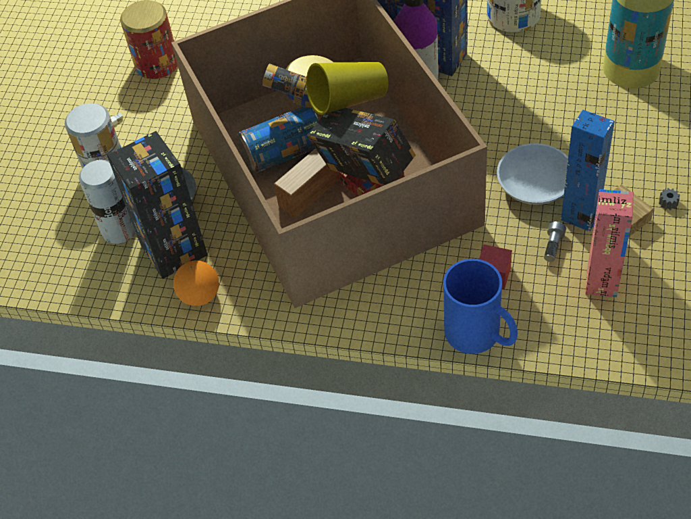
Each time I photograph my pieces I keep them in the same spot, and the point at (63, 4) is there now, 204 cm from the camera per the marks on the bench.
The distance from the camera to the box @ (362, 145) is 158 cm.
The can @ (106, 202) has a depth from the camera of 163 cm.
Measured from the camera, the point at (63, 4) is 204 cm away.
